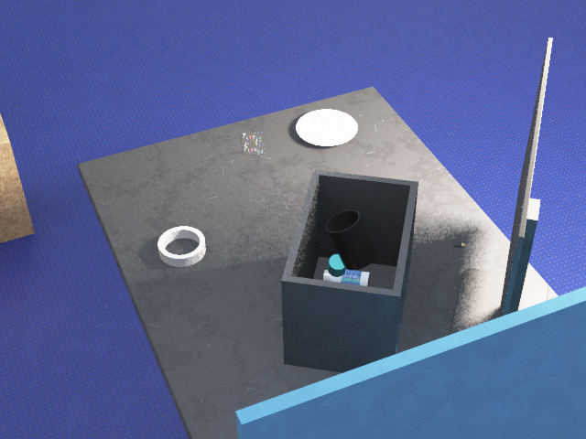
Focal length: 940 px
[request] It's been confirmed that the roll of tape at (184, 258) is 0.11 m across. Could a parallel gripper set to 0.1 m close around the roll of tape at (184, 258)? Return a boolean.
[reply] false
